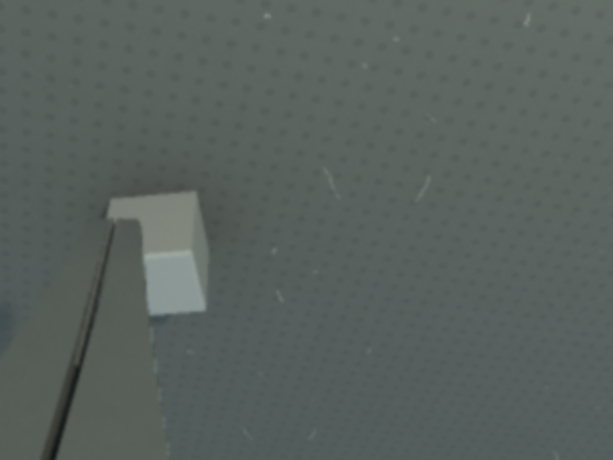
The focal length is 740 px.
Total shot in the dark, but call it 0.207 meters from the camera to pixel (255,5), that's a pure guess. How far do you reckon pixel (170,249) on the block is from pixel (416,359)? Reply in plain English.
The direct distance between pixel (170,249) on the block and pixel (416,359) works out to 0.159 meters.
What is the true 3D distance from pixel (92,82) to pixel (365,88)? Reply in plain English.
A straight line from pixel (92,82) to pixel (365,88) would be 0.094 meters long.
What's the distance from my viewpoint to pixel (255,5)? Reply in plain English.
Pixel (255,5) is at a depth of 0.232 meters.
